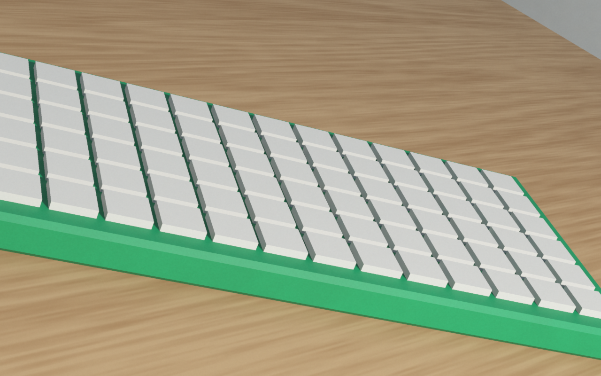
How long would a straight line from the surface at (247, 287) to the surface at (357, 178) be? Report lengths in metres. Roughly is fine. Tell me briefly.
Around 0.1 m, point to point.
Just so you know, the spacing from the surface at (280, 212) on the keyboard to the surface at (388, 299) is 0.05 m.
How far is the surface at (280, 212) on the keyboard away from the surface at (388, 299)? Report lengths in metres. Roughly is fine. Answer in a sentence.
I'll go with the given 0.05 m.
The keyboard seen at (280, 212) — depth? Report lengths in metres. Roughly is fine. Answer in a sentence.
The camera is 0.44 m from the keyboard seen at (280, 212).
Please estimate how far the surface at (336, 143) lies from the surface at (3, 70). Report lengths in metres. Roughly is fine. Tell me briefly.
0.14 m
